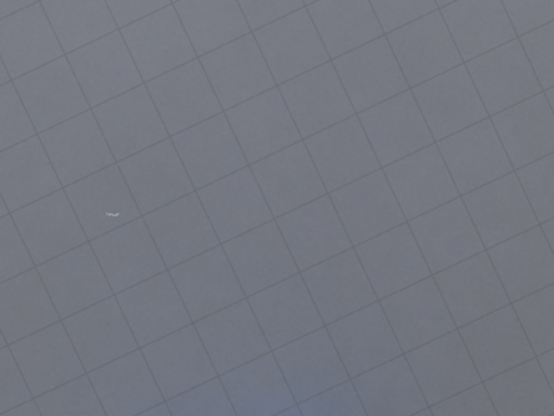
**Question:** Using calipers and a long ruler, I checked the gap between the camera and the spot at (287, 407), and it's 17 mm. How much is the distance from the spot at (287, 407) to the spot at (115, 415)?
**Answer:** They're about 5.3 cm apart.

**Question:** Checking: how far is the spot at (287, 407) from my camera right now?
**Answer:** 17 mm can't be right. It looks like about 16.8 cm.

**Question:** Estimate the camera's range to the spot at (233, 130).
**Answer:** Roughly 16.9 cm.

